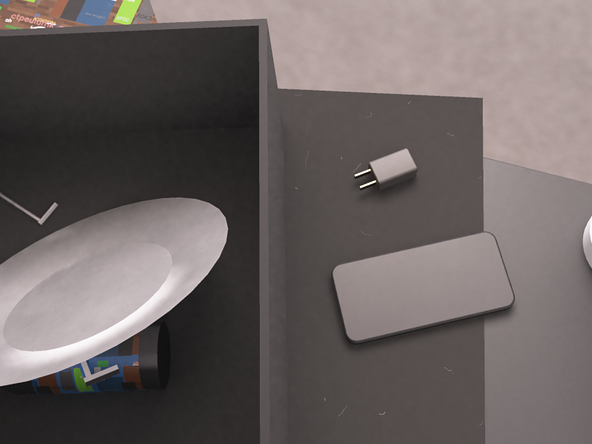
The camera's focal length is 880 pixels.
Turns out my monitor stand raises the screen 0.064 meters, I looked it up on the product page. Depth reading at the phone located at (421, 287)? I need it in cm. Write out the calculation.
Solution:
Real size ≈ 7.3 cm
Edge pixels: (413, 247), (432, 326)
Size in the image = √((432 - 413)² + (326 - 247)²) = 81 px
Distance = focal length · real size / size in the image = 880 · 7.3 / 81 = 79.3 cm
